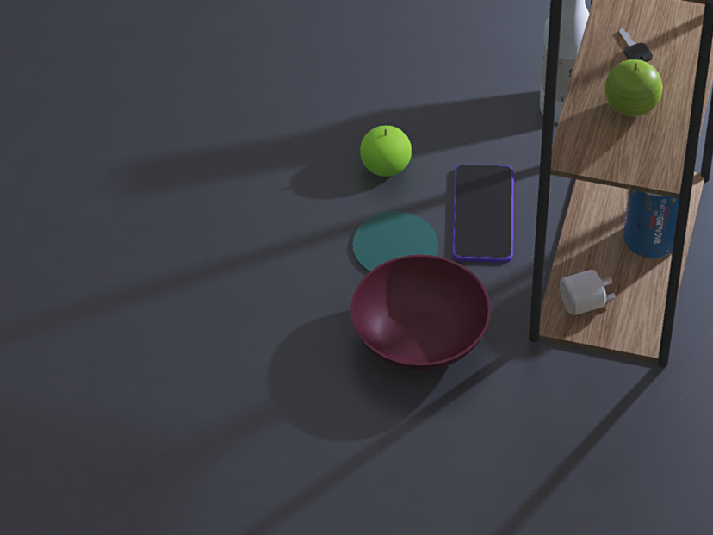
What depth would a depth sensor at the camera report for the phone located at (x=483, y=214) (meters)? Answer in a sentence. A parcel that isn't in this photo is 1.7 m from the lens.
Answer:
The range from the camera to the phone located at (x=483, y=214) is 3 m.
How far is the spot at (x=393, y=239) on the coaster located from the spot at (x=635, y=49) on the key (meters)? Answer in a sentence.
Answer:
As the crow flies, the spot at (x=393, y=239) on the coaster to the spot at (x=635, y=49) on the key is 0.4 m.
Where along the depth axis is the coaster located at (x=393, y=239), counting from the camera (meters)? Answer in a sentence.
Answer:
The coaster located at (x=393, y=239) sits 3 m from the camera.
